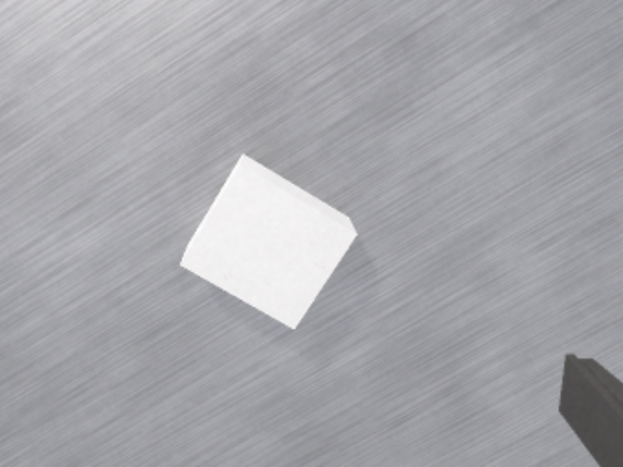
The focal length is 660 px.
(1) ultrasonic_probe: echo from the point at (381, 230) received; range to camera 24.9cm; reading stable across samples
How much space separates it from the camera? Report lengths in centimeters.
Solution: 24.9cm
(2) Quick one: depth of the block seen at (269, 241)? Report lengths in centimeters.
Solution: 22.2cm
